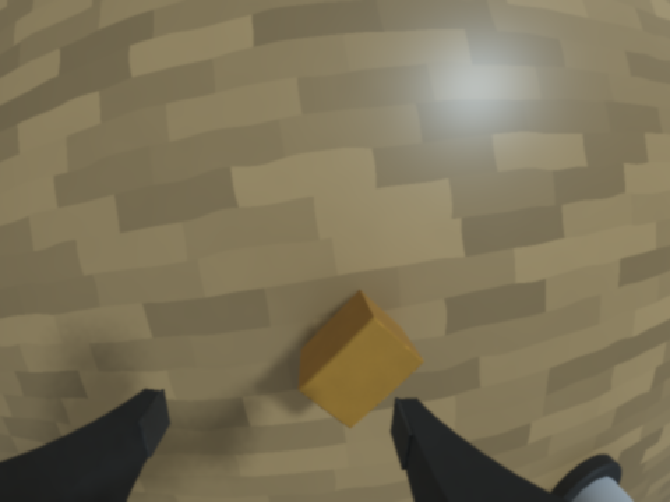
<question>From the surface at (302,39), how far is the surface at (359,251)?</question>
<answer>They're about 126mm apart.</answer>
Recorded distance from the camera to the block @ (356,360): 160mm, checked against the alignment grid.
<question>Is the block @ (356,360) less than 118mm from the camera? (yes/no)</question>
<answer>No</answer>
